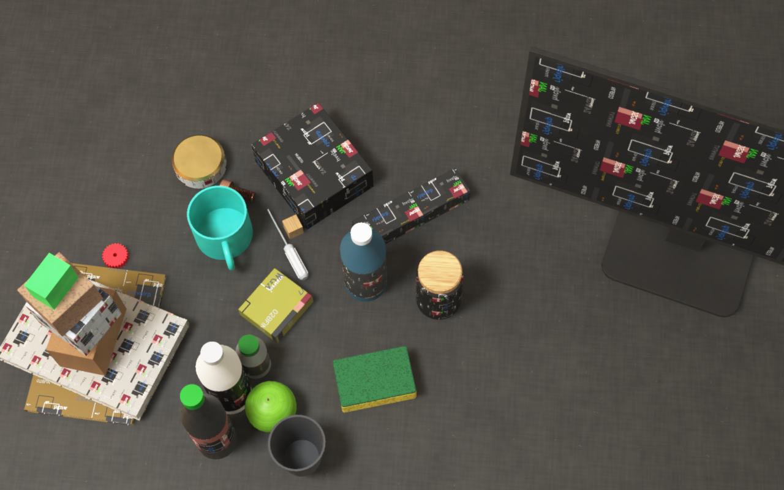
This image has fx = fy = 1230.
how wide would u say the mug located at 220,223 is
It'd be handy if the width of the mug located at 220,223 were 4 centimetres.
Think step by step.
Distance from the camera ~ 192.2 cm
Opposite edges: (189, 203), (250, 241)
Size in pixels = sqrt((250 - 189)**2 + (241 - 203)**2) = 72 px
Actual size = distance from the camera * size in pixels / focal length = 192.2 * 72 / 1230 = 11.3 cm
